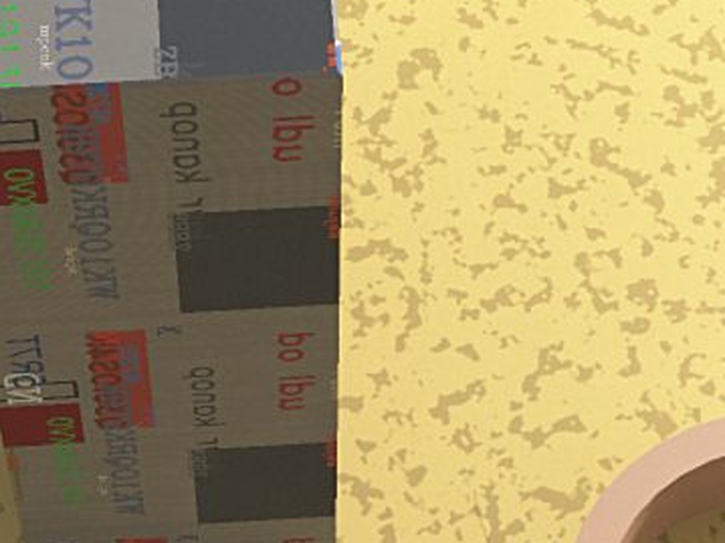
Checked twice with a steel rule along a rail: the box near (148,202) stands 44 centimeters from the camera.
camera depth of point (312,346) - 48 centimeters.
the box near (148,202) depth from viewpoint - 44 centimeters.
